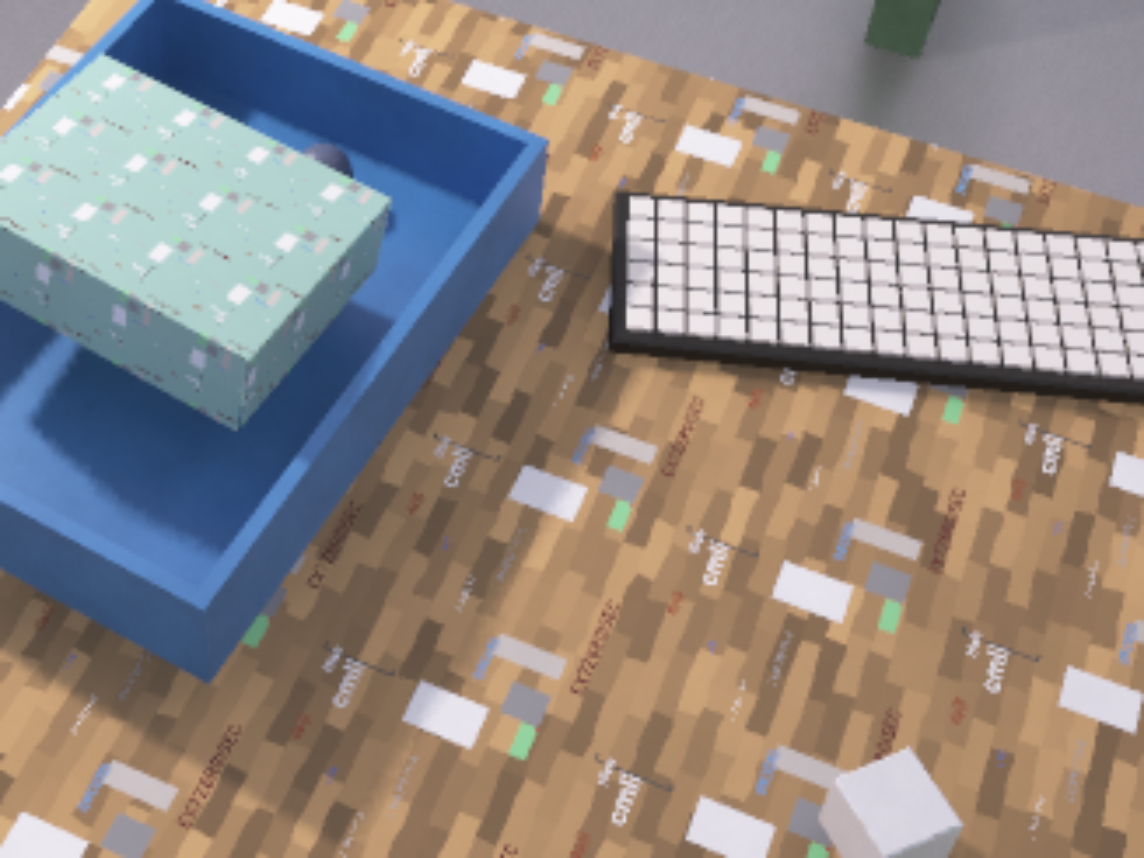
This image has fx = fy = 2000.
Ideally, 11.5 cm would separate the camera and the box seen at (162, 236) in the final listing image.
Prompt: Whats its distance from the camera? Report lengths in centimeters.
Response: Around 115.6 cm.

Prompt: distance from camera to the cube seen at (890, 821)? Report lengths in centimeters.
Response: Around 97.9 cm.

